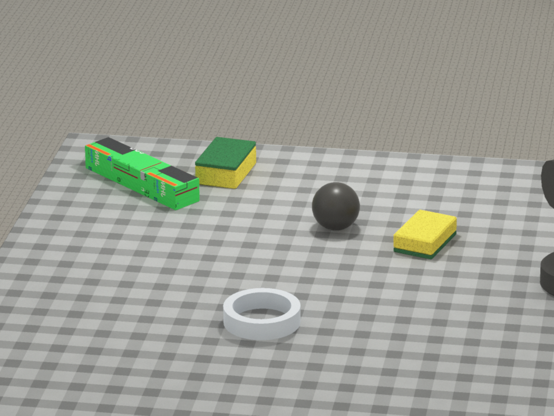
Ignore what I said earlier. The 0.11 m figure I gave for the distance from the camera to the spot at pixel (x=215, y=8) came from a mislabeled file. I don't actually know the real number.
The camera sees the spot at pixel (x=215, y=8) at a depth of 6.42 m.
